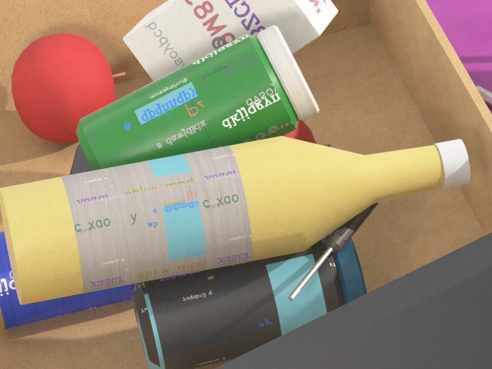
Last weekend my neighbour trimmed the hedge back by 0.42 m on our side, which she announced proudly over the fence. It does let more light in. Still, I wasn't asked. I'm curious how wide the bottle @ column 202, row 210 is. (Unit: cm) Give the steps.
Distance from the camera ≈ 174.7 cm
Edges: (227, 145), (248, 261)
Apparent size = sqrt((248 - 227)^2 + (261 - 145)^2) = 118 px
Focal length ≈ 2730 px
Physical size = distance from the camera * apparent size / focal length = 174.7 * 118 / 2730 = 7.6 cm
